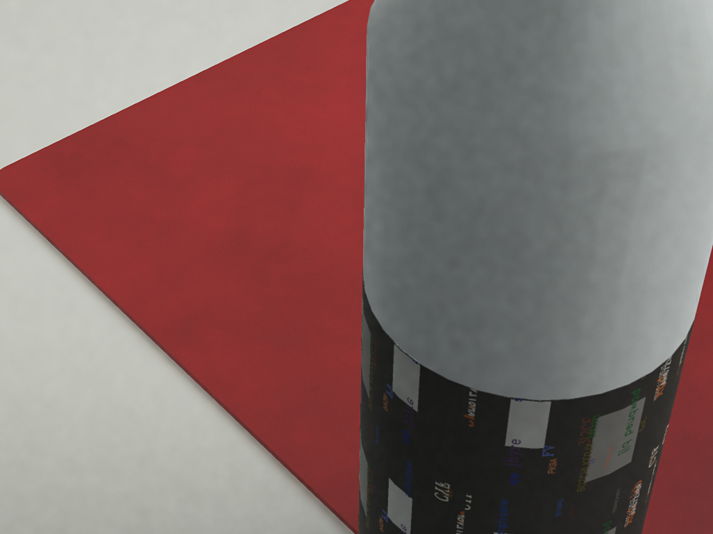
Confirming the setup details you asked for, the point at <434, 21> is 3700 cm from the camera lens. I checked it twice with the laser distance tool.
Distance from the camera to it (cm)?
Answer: I think there's been a mix-up: it looks like 30.2 cm, not 3700 cm.
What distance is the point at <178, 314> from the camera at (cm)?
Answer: 58.4 cm.
